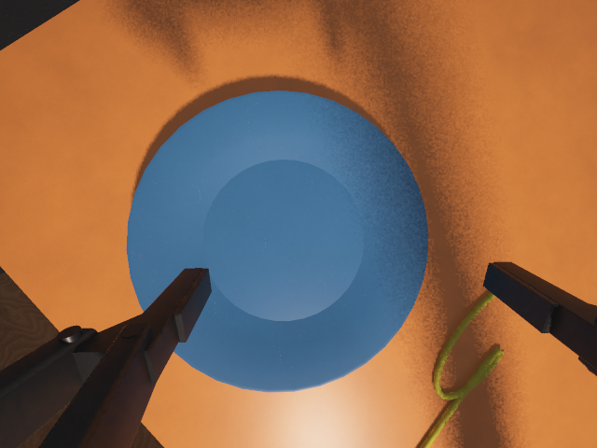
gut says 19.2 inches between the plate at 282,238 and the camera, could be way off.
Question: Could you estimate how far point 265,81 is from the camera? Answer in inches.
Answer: approx. 9.7 inches

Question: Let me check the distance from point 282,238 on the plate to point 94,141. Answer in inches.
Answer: approx. 7.3 inches

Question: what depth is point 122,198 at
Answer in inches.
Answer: approx. 9.1 inches

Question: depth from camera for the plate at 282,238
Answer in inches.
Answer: approx. 9.6 inches

